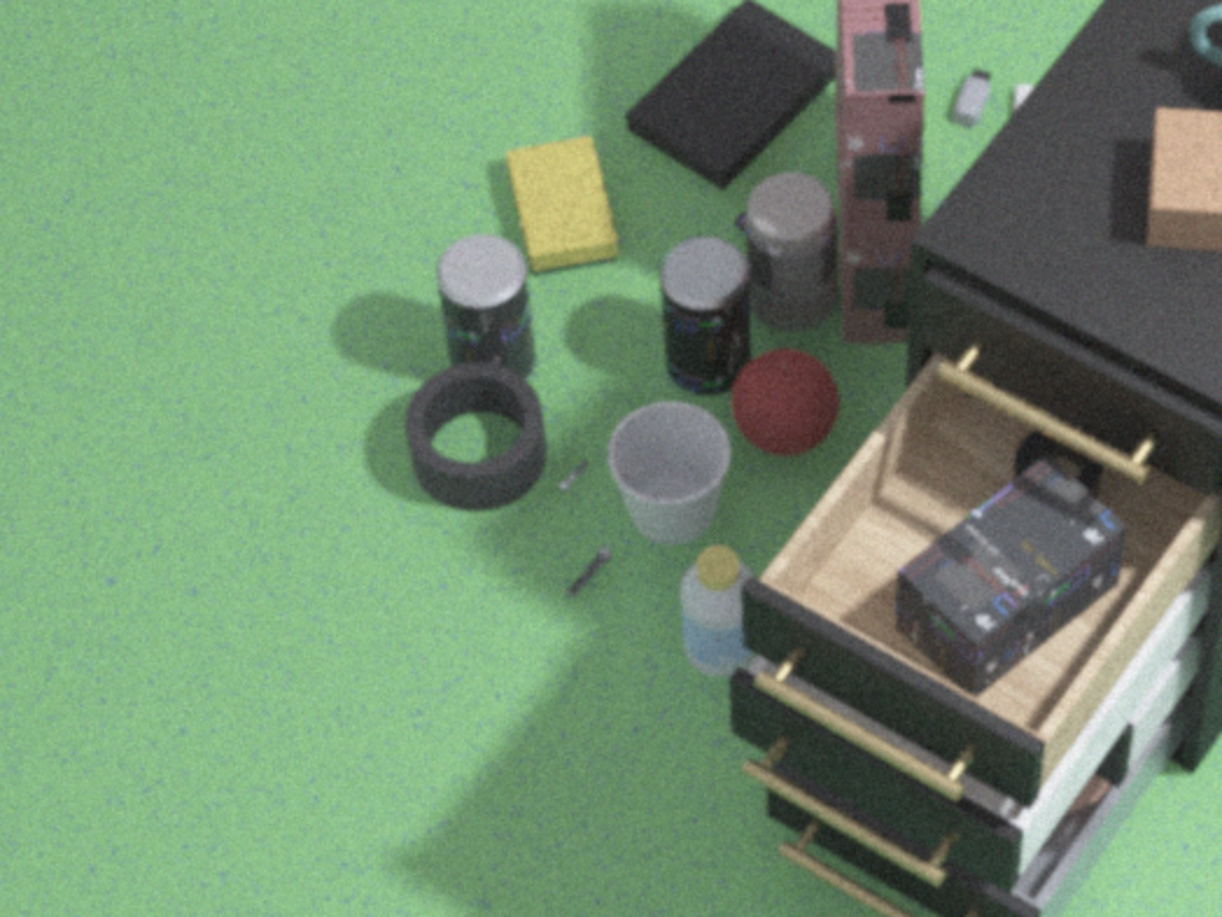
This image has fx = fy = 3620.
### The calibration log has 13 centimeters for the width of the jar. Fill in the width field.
13 centimeters

